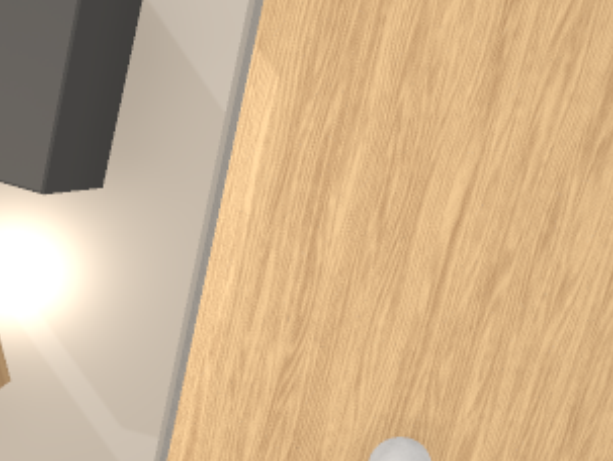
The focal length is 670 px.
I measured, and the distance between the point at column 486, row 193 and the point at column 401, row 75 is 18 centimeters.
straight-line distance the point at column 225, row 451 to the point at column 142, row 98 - 74.3 centimeters.
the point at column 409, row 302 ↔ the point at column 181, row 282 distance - 65.3 centimeters.
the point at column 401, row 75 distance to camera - 85.8 centimeters.
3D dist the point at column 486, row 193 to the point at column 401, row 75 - 18 centimeters.
